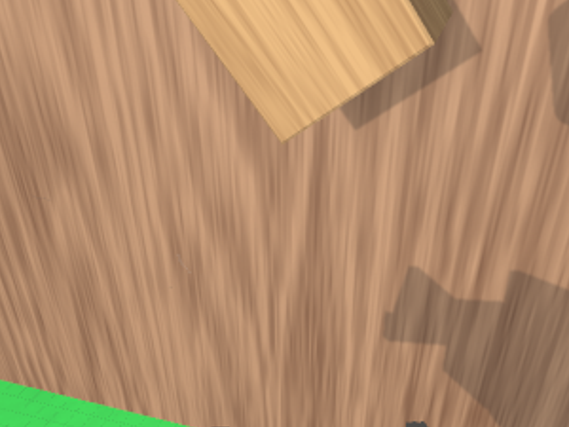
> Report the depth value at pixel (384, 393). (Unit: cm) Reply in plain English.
About 26.1 centimetres from the camera.
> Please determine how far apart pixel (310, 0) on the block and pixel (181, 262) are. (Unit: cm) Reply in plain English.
Around 15.5 centimetres.
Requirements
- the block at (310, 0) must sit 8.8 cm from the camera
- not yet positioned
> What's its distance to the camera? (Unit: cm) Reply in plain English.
14 centimetres.
